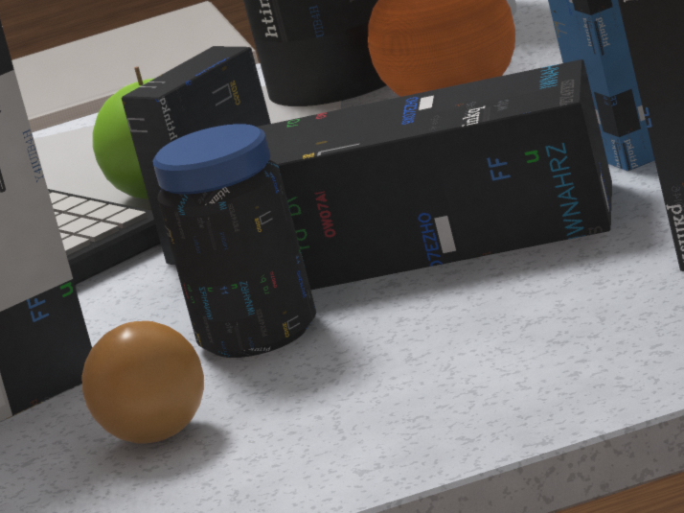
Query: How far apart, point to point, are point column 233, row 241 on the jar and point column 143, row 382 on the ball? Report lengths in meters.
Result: 0.11m.
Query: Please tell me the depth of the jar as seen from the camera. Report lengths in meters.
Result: 1.83m.
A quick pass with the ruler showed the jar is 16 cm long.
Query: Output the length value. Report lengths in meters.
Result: 0.16m.
